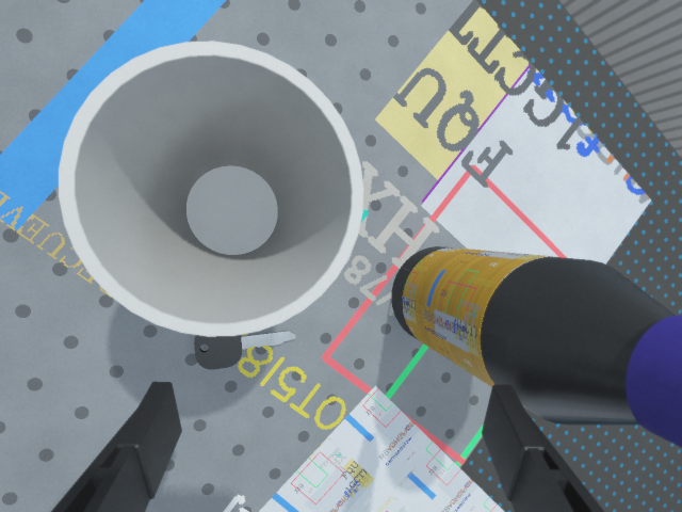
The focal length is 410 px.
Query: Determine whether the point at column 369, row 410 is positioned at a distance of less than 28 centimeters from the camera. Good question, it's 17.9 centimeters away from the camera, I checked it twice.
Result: yes
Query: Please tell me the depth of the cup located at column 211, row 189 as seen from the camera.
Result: 15.4 centimeters
